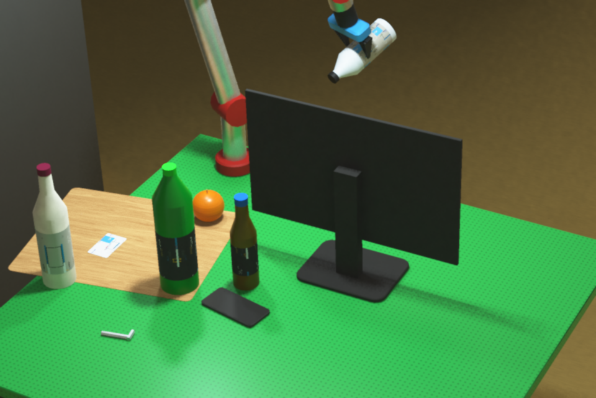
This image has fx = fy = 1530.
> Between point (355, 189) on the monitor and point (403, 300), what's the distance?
0.9 feet.
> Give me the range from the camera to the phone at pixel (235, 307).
11 feet.
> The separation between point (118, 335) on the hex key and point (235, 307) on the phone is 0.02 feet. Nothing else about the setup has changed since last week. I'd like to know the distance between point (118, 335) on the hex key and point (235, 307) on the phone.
That 0.02 feet doesn't fit this picture. I'd estimate 0.9 feet.
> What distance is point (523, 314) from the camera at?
10.9 feet.
